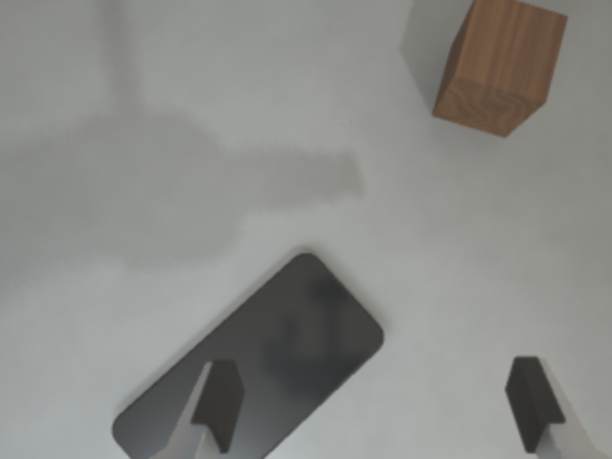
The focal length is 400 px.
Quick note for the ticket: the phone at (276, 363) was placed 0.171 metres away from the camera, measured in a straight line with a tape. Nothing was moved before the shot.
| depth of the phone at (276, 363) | 0.171 metres |
